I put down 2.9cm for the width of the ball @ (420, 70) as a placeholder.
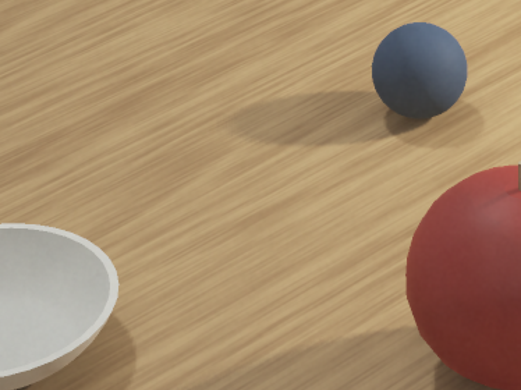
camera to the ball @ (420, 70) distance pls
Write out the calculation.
True size ≈ 3.9 cm
Edge pixels: (385, 104), (453, 36)
Size in pixels = √((453 − 385)² + (104 − 36)²) = 96 px
Focal length ≈ 1930 px
Distance = focal length × true size / size in pixels = 1930 × 3.9 / 96 = 78.4 cm
